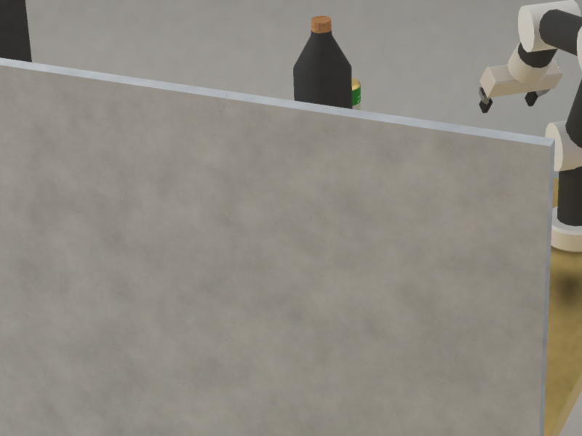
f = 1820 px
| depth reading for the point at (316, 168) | 2.12 meters |
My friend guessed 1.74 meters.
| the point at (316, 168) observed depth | 2.12 meters |
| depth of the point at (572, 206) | 2.66 meters |
